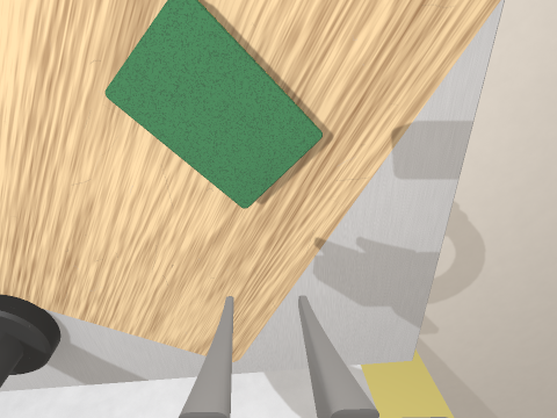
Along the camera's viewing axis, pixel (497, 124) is 118.7 centimetres out.
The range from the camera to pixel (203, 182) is 22.9 centimetres.
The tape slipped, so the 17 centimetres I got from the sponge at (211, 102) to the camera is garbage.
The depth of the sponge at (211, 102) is 18 centimetres.
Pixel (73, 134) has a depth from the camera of 20.1 centimetres.
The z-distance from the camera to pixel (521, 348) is 184.1 centimetres.
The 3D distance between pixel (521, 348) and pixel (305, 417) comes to 190.3 centimetres.
